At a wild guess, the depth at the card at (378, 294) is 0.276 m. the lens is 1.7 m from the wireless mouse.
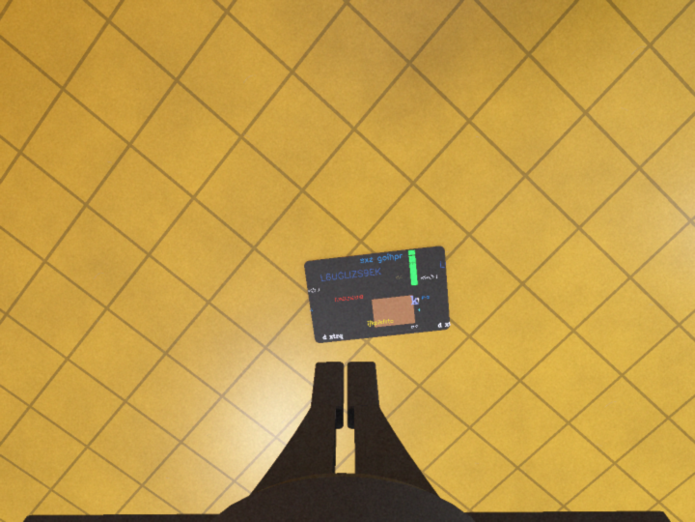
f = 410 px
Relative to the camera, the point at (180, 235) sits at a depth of 0.248 m.
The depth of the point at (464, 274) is 0.251 m.
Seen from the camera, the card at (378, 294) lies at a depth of 0.254 m.
